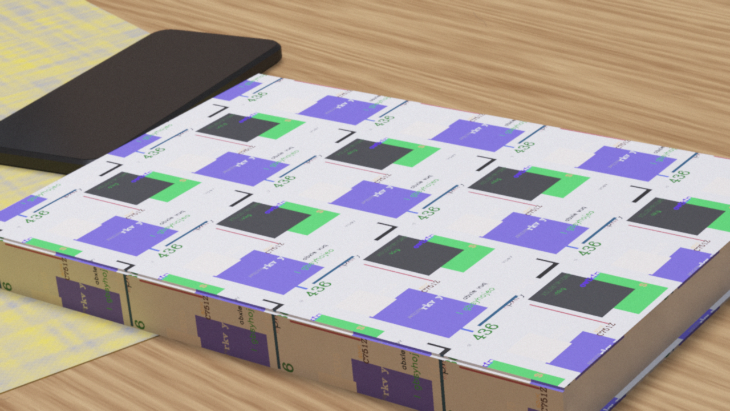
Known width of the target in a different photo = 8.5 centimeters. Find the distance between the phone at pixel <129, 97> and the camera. Depth: 83.2 centimeters.
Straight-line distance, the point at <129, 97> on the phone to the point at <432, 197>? ~20.7 centimeters
